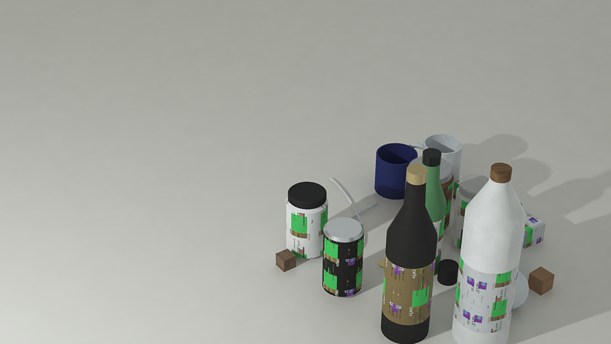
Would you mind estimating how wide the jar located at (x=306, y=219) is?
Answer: I'd estimate 0.07 meters.
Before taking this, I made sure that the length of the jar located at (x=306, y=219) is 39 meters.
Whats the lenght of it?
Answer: It looks closer to 0.13 meters, so I'd double-check that 39 meters.
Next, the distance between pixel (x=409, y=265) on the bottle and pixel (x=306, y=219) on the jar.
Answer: roughly 0.27 meters
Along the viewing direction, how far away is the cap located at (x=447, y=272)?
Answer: Roughly 1.72 meters from the viewpoint.
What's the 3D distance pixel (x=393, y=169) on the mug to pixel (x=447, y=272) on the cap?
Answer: The distance is about 0.27 meters.
